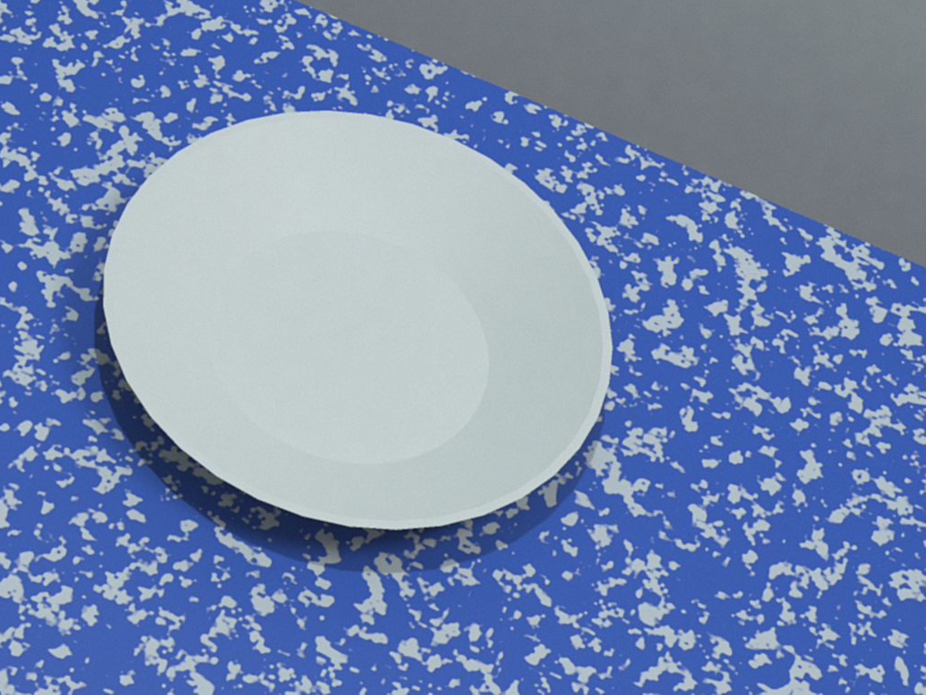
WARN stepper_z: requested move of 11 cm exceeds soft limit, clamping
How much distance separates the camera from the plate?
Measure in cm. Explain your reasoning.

Physical span ≈ 16.1 cm
Edge pixels: (105, 262), (608, 377)
Span in pixels = √((608 - 105)² + (377 - 262)²) = 516 px
Focal length ≈ 2870 px
Depth = focal length × physical span / span in pixels = 2870 × 16.1 / 516 = 89.5 cm
